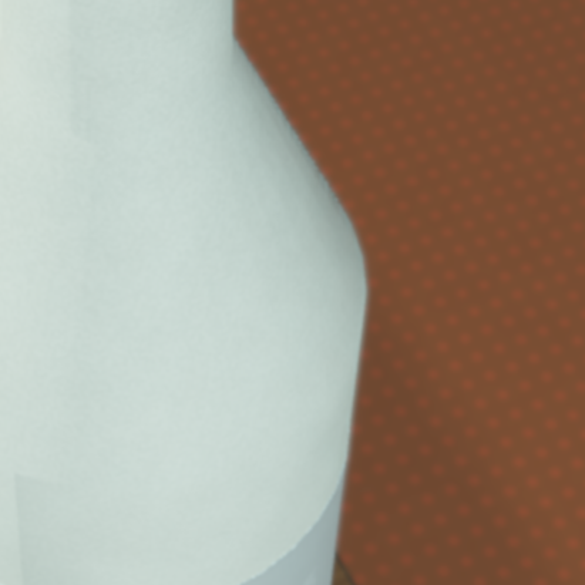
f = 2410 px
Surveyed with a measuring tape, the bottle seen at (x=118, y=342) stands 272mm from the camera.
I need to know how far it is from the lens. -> The camera is 272mm from the bottle seen at (x=118, y=342).
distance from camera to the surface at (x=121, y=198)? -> That's 263mm.
